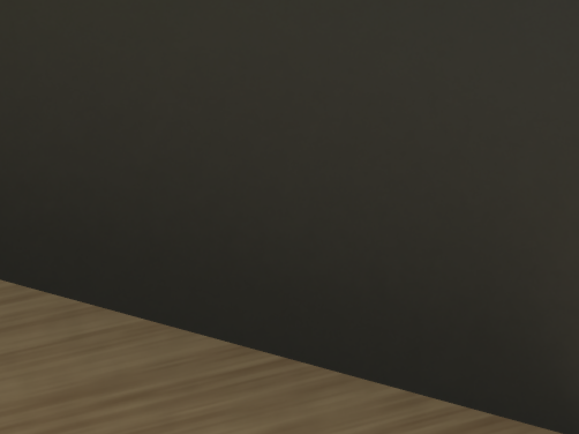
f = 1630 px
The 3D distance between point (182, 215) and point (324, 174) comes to 47 mm.
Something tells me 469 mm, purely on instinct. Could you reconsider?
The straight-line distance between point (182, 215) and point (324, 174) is 47 mm.
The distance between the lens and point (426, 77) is 404 mm.
